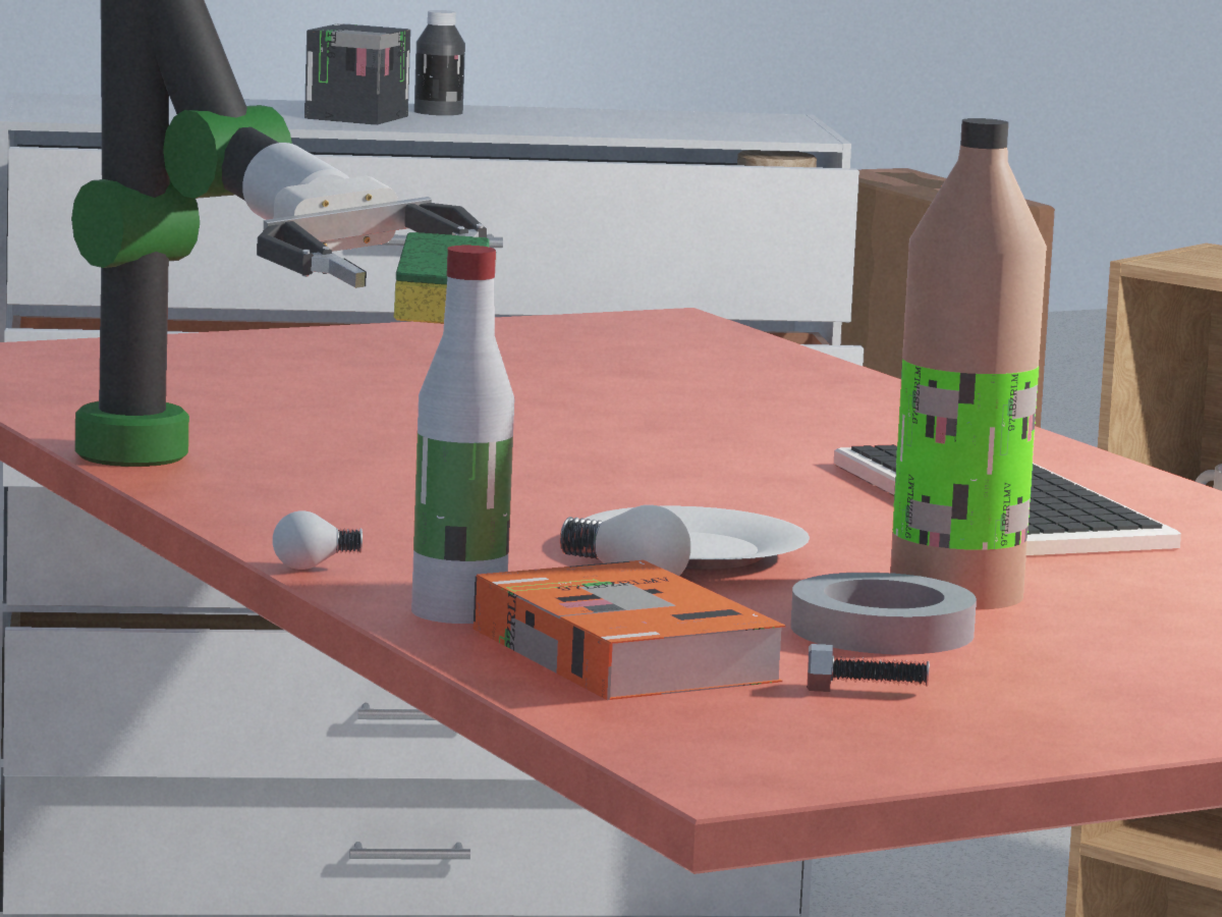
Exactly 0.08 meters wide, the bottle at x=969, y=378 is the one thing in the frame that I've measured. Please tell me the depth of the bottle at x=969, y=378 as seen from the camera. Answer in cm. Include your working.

Actual span ≈ 8.0 cm (as stated)
Edge pixels: (903, 359), (1038, 367)
Span in the image = √((1038 - 903)² + (367 - 359)²) = 135 px
Focal length ≈ 4010 px
Distance from the camera = focal length × actual span / span in the image = 4010 × 8.0 / 135 = 237.6 cm
